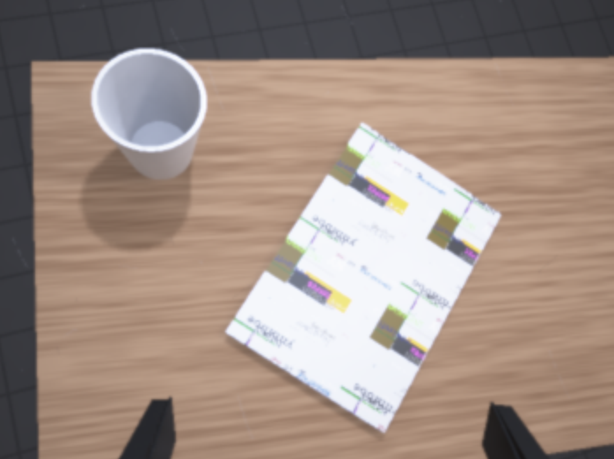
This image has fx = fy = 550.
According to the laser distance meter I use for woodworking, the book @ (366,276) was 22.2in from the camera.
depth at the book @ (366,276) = 22.2in
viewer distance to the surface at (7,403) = 19.3in
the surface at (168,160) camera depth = 19.7in
